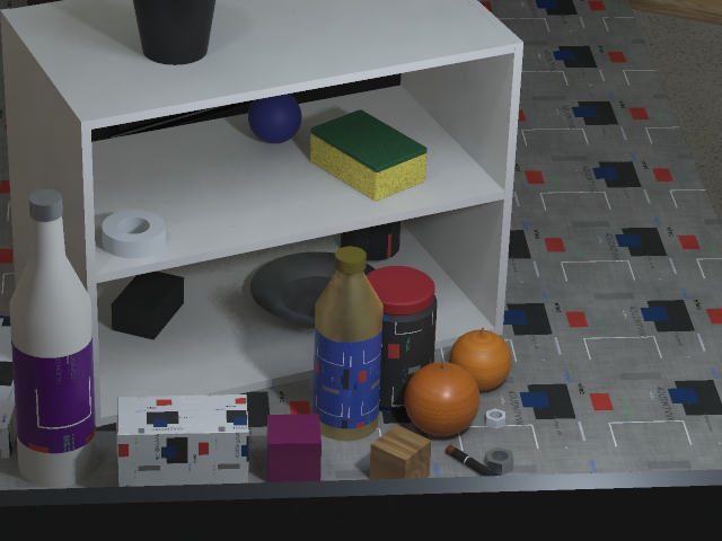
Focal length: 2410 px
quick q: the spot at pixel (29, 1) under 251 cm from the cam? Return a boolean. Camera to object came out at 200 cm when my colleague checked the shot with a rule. True
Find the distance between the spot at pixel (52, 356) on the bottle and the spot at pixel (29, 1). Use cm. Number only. 47
